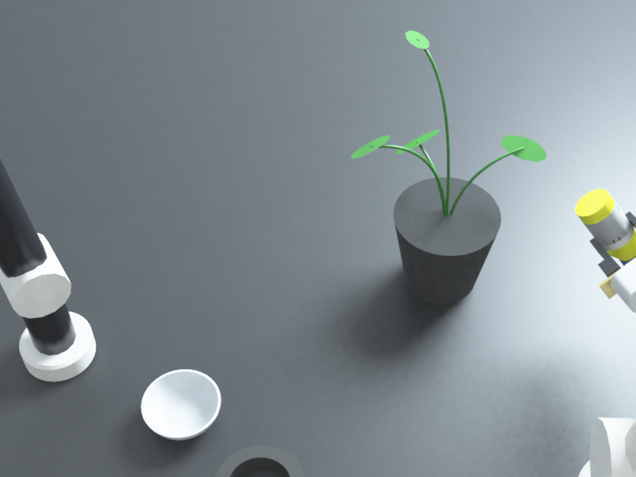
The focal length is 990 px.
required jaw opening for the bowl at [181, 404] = 98 millimetres
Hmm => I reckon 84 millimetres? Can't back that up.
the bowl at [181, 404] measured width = 98 millimetres
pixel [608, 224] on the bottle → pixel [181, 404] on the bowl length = 580 millimetres
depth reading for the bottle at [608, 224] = 1199 millimetres
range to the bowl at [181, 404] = 1261 millimetres
